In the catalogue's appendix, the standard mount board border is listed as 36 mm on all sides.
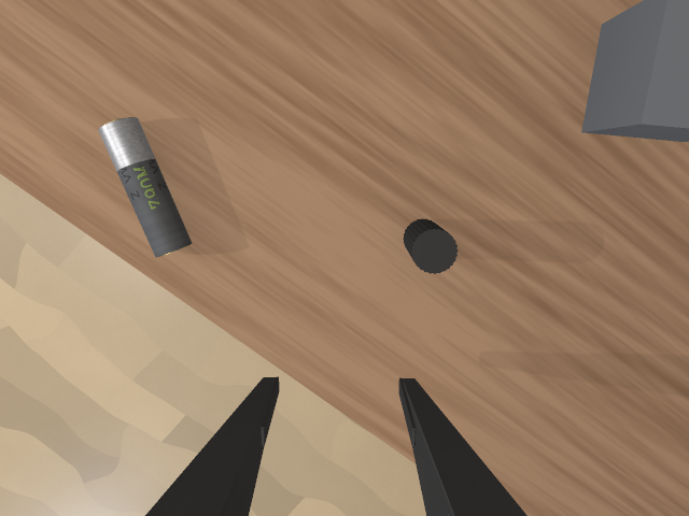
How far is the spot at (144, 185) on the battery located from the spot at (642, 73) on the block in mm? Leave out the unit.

165

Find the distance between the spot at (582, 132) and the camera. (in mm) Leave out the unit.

175

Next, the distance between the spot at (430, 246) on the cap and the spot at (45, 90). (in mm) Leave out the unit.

154

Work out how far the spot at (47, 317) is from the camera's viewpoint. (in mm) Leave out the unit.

195

